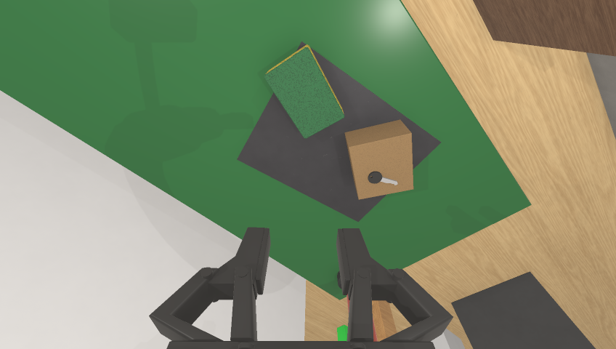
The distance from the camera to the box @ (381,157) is 37 cm.
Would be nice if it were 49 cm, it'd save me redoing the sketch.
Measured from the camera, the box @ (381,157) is 37 cm away.
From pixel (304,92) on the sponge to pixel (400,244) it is 41.8 cm.
